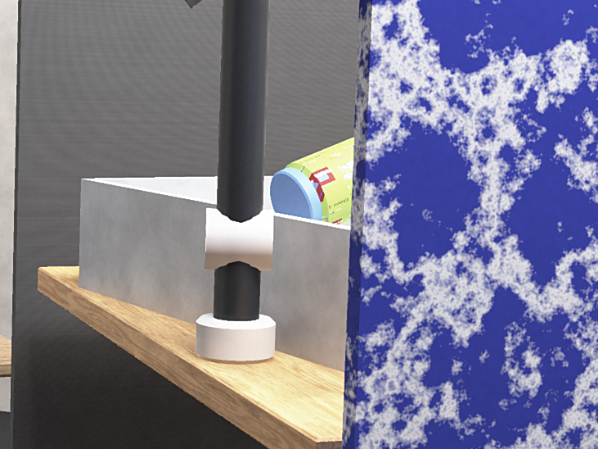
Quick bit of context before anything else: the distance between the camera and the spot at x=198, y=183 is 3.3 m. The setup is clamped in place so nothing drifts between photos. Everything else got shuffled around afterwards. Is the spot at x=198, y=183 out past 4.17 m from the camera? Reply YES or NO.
NO.
